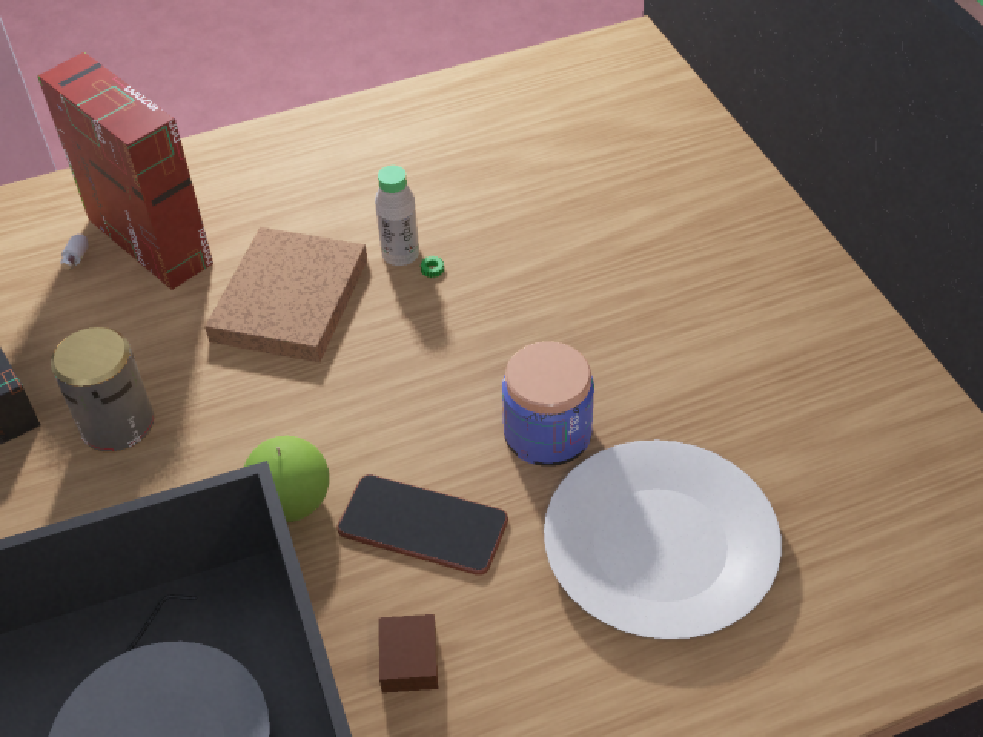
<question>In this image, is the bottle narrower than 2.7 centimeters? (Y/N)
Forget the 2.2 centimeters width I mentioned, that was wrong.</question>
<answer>N.</answer>
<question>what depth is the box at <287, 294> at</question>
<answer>About 137.9 centimeters.</answer>
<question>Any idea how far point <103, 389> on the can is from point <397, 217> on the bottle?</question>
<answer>About 36.5 centimeters.</answer>
